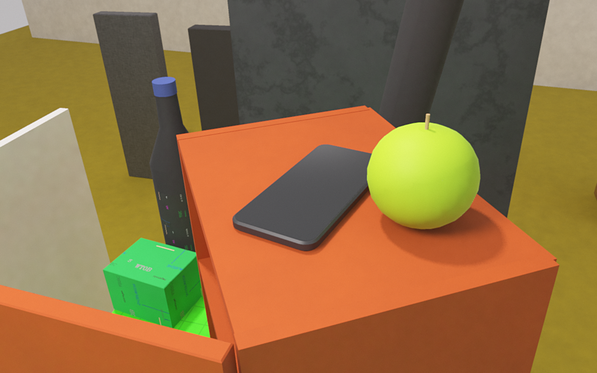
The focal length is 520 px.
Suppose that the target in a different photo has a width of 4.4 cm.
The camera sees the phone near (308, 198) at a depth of 38.7 cm.
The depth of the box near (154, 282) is 68 cm.
